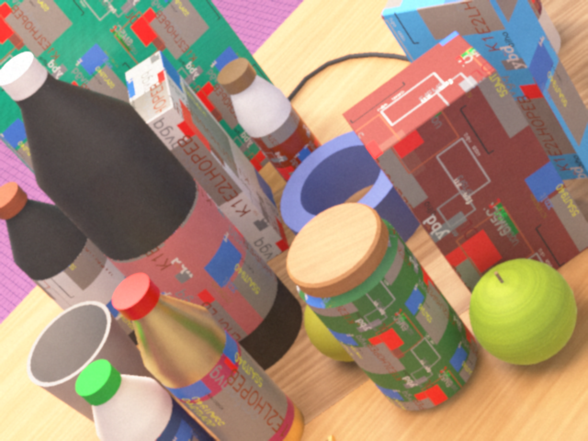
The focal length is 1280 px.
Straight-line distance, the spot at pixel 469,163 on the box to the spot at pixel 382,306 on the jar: 11.2 cm.
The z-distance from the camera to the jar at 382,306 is 82.7 cm.
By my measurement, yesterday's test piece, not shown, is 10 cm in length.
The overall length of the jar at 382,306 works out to 15.7 cm.
